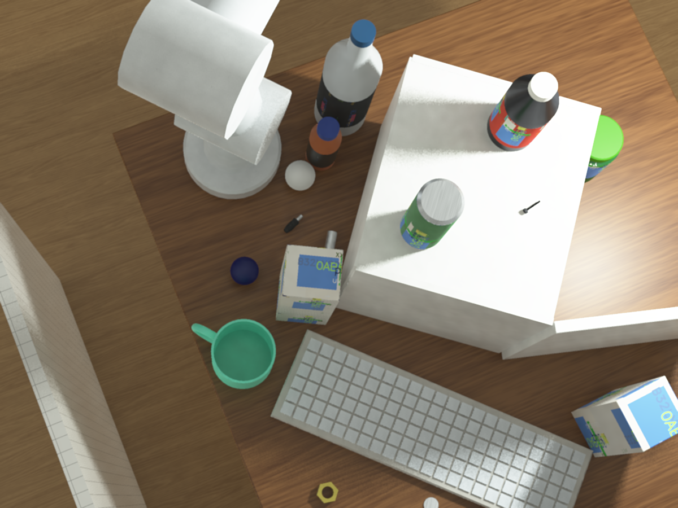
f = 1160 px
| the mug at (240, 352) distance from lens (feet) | 5 |
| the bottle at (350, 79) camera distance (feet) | 5 |
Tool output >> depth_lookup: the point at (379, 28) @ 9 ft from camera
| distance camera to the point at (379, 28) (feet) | 9 |
